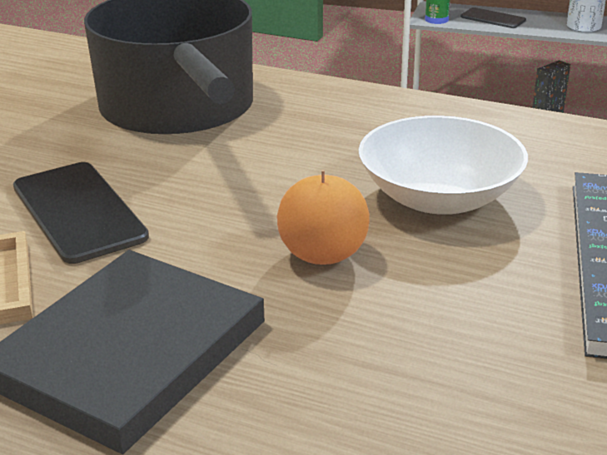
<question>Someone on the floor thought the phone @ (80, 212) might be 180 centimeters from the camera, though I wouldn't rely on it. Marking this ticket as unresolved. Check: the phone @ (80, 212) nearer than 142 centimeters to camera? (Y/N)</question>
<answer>Y</answer>
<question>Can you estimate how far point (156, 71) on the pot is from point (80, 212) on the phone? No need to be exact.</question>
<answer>18 centimeters</answer>
